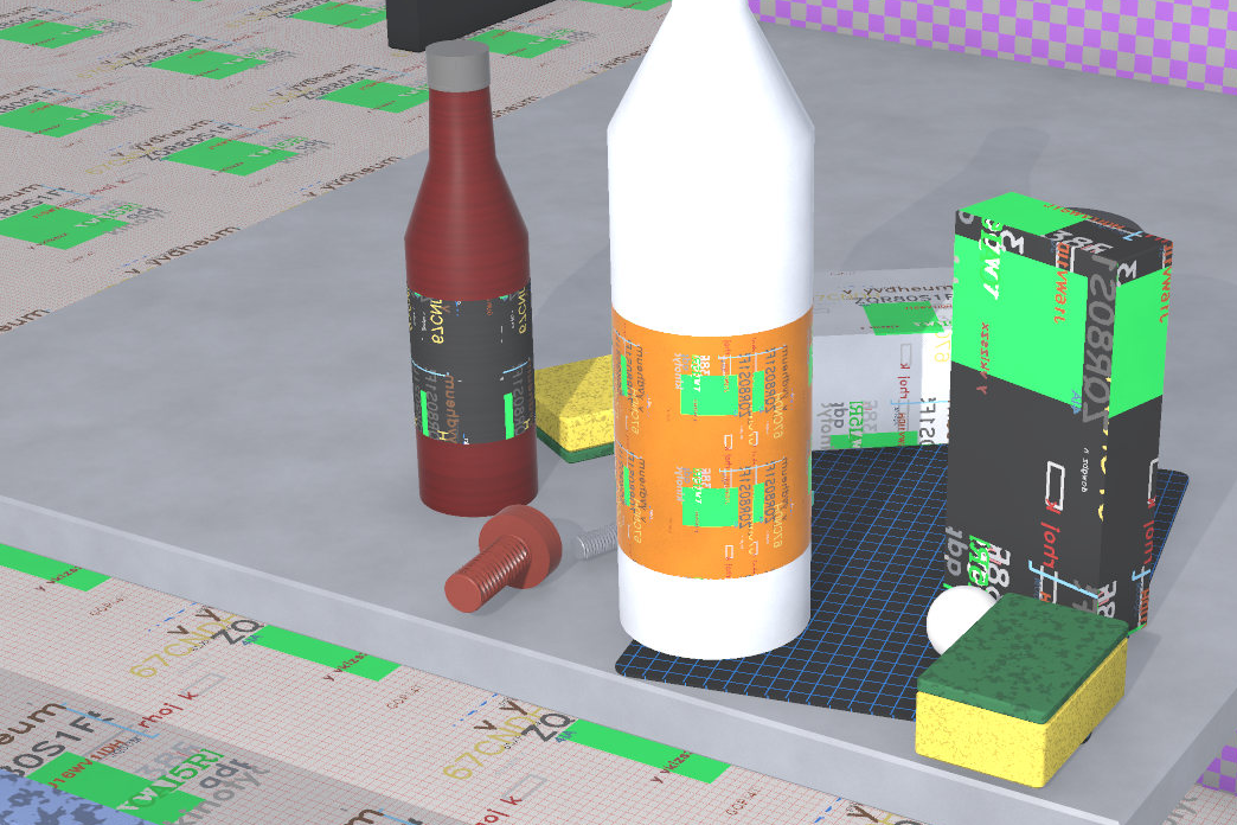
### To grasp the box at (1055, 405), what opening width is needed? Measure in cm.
Just about 9.9 cm.

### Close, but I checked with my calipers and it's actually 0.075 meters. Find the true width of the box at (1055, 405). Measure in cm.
No need to estimate: it's 7.5 cm.

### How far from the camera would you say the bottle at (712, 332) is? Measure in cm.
The camera is 82.4 cm from the bottle at (712, 332).

